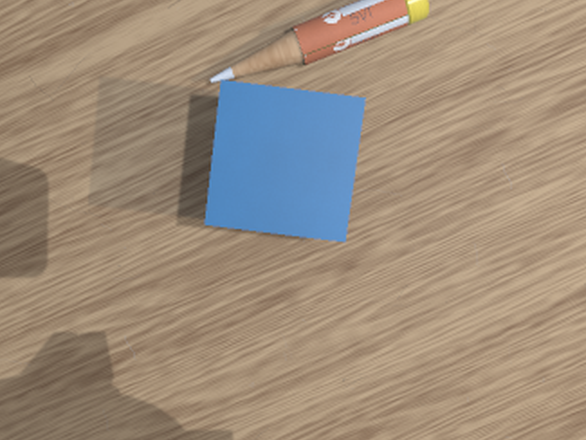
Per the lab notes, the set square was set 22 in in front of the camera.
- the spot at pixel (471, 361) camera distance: 12.1 in
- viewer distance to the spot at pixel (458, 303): 12.1 in
